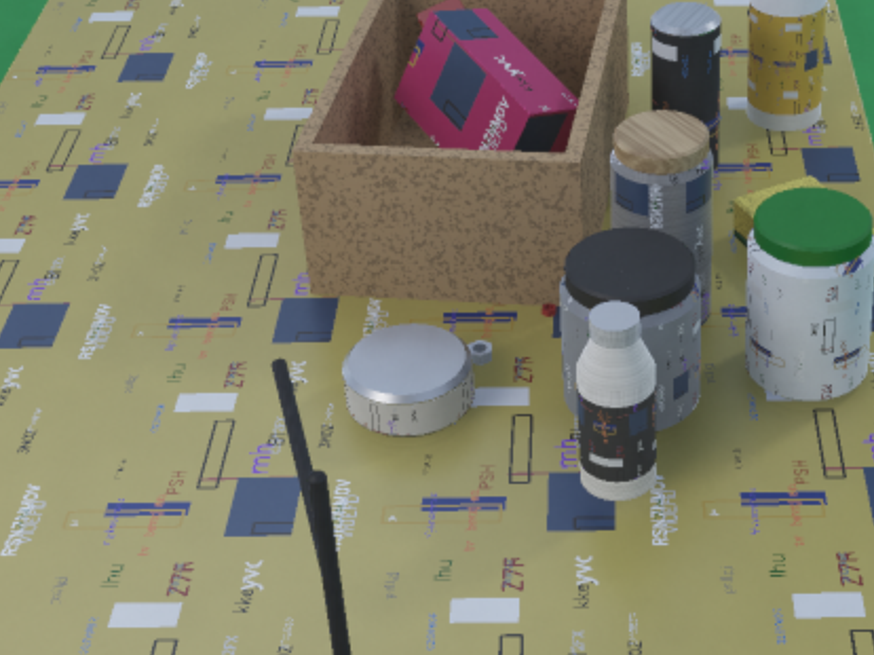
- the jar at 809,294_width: 0.078 meters
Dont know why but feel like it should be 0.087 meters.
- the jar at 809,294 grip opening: 0.078 meters
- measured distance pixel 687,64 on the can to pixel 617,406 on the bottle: 0.374 meters
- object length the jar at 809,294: 0.137 meters
